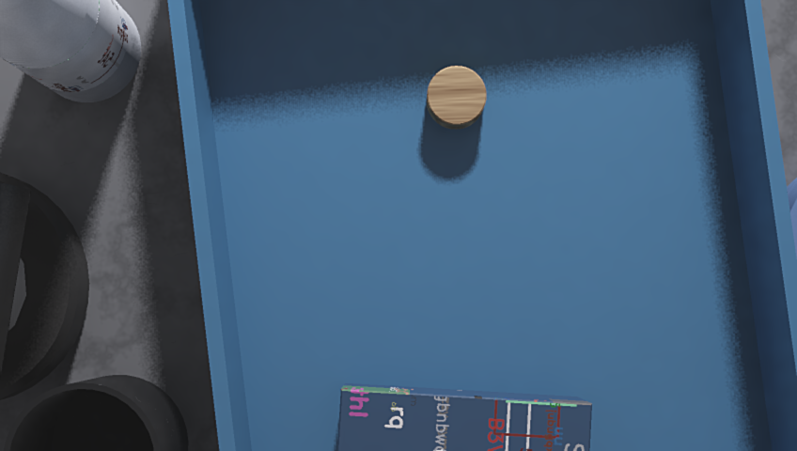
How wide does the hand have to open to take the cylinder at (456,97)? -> 0.032 meters
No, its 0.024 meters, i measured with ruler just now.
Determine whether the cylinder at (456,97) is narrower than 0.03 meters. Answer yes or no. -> yes
